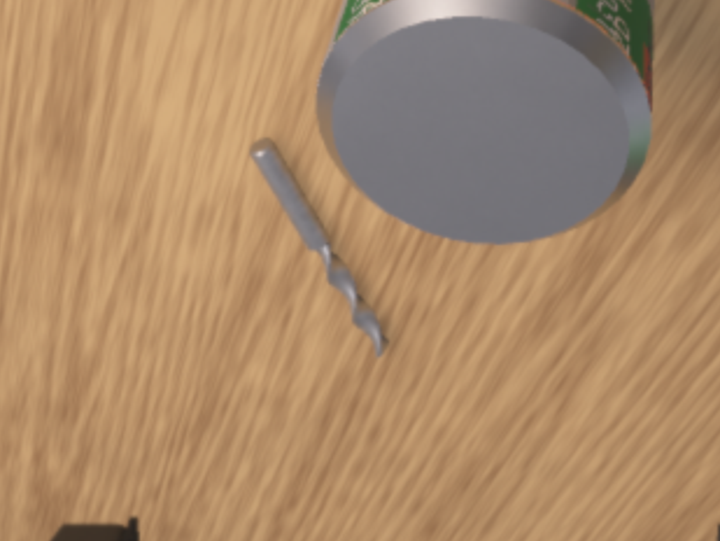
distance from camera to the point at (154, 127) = 439 millimetres
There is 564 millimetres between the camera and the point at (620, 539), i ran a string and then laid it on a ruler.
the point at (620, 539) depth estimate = 564 millimetres
